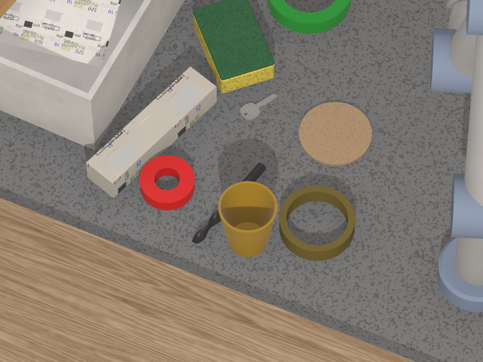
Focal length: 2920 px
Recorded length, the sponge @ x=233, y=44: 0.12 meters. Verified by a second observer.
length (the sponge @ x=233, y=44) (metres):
0.12
